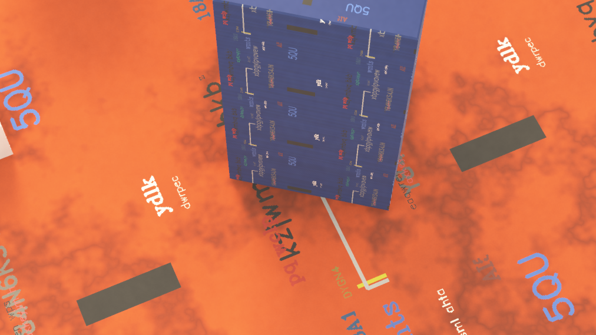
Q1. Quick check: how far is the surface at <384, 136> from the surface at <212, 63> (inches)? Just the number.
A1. 6.2

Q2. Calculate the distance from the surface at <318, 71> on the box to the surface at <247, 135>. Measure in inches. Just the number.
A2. 3.5

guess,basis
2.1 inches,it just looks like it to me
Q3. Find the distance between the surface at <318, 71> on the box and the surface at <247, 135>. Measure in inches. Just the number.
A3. 3.5

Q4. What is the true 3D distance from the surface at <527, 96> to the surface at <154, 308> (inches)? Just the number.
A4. 9.8

